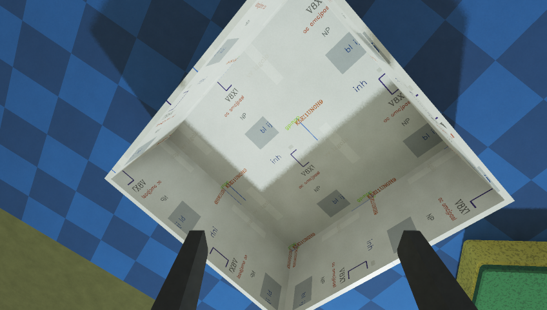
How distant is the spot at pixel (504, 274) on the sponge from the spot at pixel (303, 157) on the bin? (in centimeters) 15
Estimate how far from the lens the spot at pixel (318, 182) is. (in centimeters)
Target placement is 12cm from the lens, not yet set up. 21
